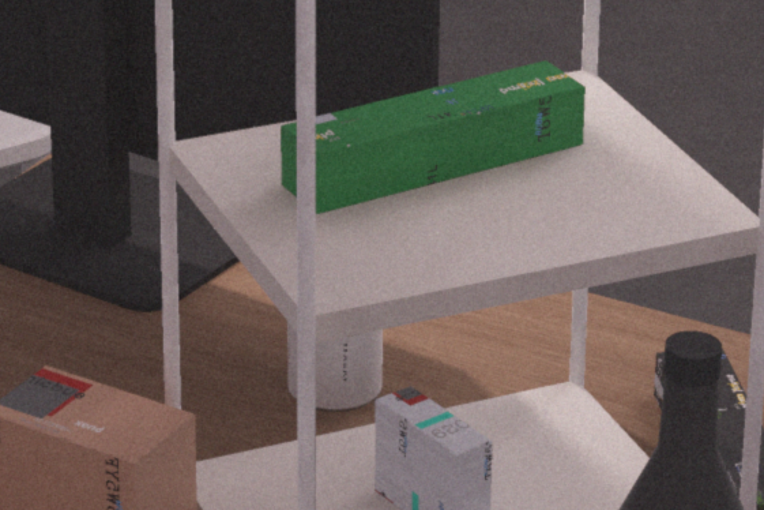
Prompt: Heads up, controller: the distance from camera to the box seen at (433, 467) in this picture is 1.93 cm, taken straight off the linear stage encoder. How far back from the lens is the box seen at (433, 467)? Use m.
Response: About 1.93 metres, going by the photo. Is 1.93 cm a typo?

